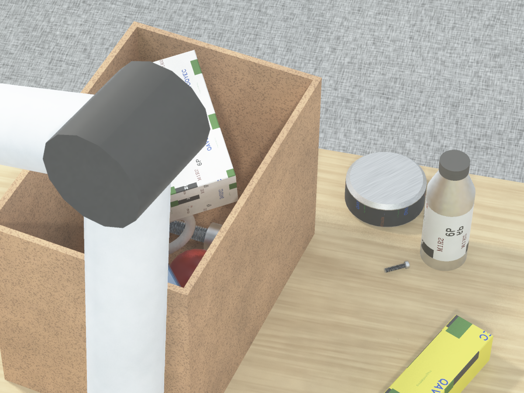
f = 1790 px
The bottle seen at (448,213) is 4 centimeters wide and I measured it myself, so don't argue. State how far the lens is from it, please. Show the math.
True size ≈ 4.0 cm (your figure)
Edges: (425, 207), (472, 213)
Size in pixels = √((472 - 425)² + (213 - 207)²) = 47 px
Depth = focal length × true size / size in pixels = 1790 × 4.0 / 47 = 152.3 cm
